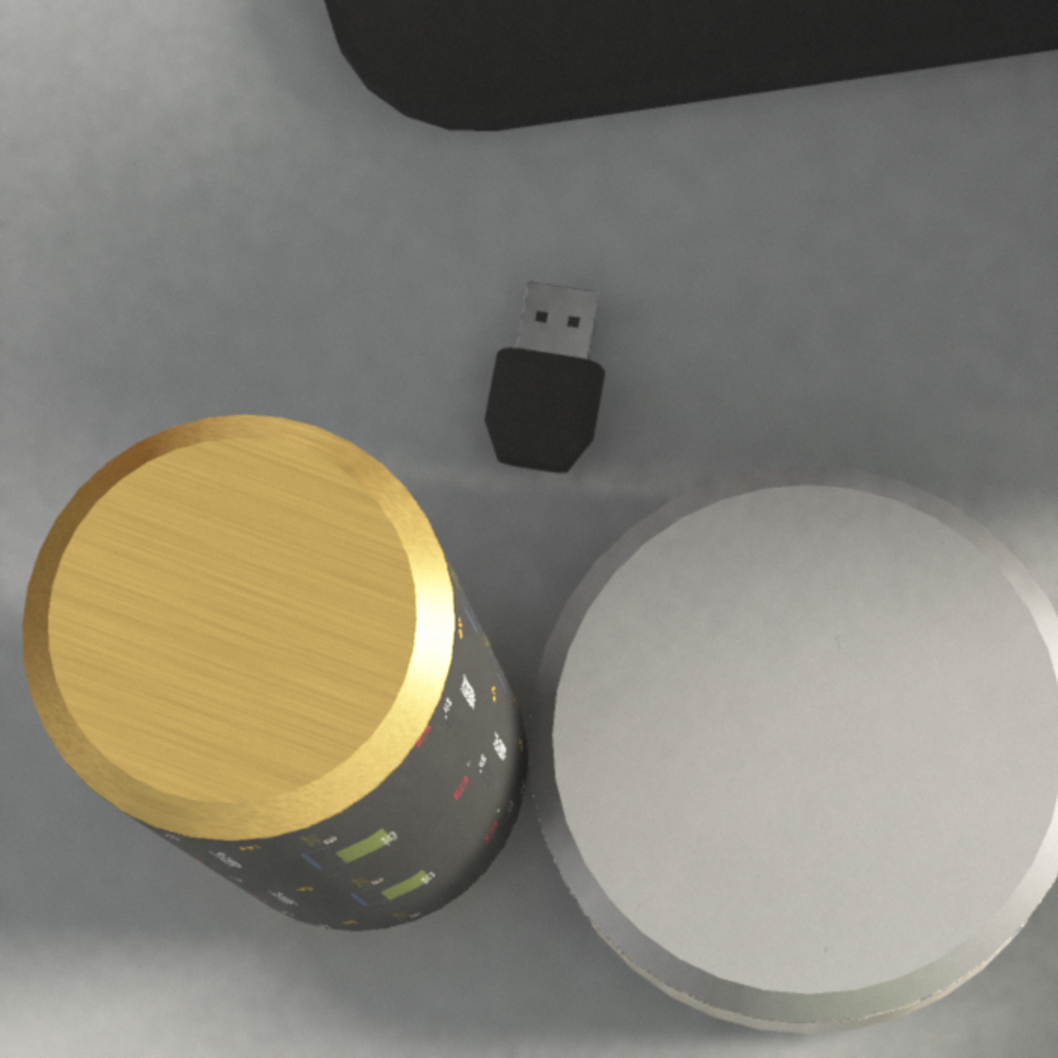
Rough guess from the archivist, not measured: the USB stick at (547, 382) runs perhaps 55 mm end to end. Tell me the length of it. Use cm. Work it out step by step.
Distance from the camera: about 54.8 cm
Edges: (532, 469), (564, 288)
Size in the image = sqrt((564 - 532)^2 + (469 - 288)^2) = 184 px
Focal length: about 3380 px
True size = distance from the camera * size in the image / focal length = 54.8 * 184 / 3380 = 3.0 cm
